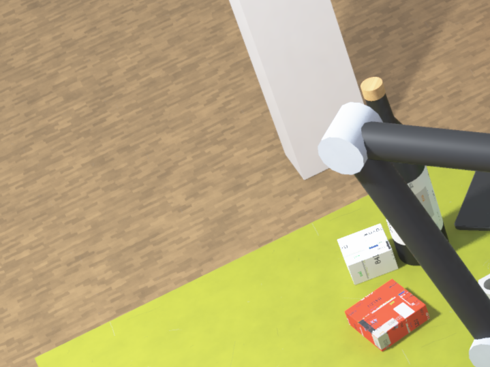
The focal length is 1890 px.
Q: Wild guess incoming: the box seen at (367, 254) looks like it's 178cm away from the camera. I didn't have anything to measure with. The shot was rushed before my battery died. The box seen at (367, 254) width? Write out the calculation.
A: Depth: about 267.2 cm
Opposite edges: (345, 262), (390, 245)
Apparent size = sqrt((390 - 345)^2 + (262 - 245)^2) = 48 px
Physical size = depth * apparent size / focal length = 267.2 * 48 / 1890 = 6.8 cm
